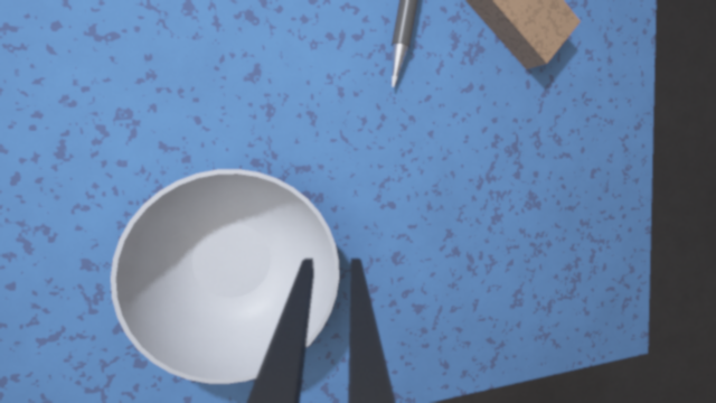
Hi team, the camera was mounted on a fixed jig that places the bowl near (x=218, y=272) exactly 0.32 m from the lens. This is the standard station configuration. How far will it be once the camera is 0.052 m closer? 0.268 m.
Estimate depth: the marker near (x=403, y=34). 0.326 m.
